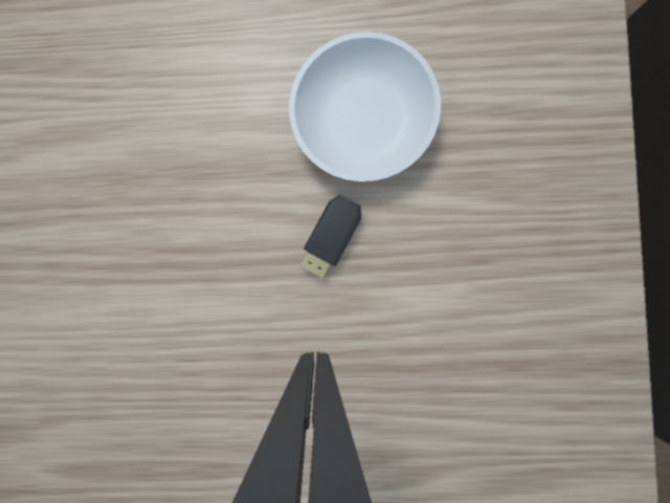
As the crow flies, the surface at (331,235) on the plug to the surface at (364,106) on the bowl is 75 mm.
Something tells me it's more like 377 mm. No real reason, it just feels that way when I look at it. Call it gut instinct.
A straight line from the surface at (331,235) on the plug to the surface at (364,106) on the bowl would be 75 mm long.
